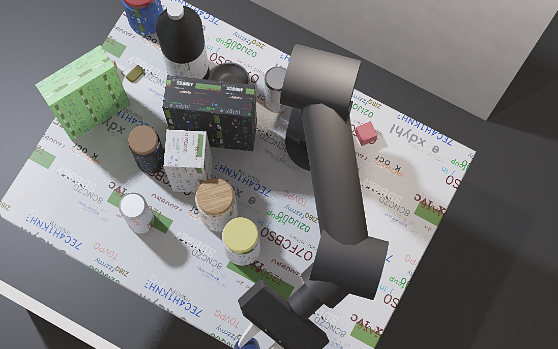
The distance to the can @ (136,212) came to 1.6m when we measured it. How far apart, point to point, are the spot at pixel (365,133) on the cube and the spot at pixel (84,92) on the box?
0.49m
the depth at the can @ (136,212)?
1.6m
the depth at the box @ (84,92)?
1.61m
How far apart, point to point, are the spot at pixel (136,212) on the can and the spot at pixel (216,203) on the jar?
0.13m
